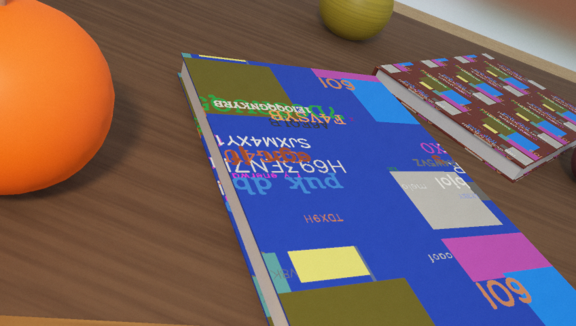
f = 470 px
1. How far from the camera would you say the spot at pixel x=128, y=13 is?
31.8 cm
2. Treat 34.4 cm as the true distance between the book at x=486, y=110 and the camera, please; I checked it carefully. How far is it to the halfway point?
17.2 cm
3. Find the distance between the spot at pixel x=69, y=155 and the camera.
15.1 cm
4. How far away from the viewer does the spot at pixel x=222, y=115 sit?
22.5 cm
